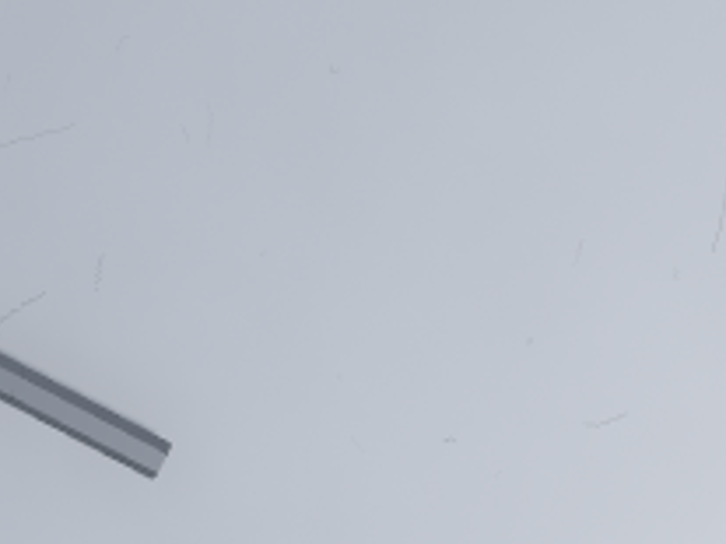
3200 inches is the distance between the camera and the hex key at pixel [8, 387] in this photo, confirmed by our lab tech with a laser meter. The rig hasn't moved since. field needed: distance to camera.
I think there's been a mix-up: it looks like 14.4 inches, not 3200 inches.
